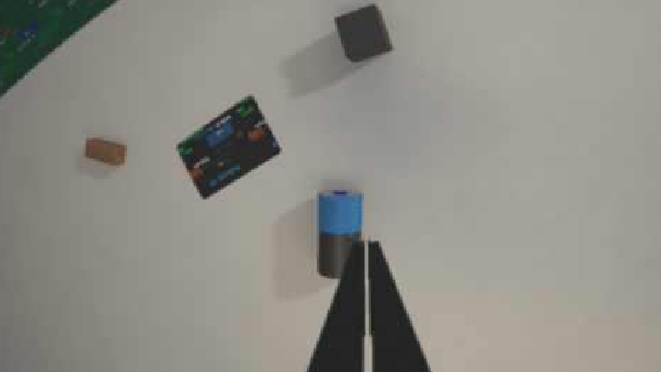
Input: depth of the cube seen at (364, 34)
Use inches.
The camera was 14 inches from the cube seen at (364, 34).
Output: 14 inches.
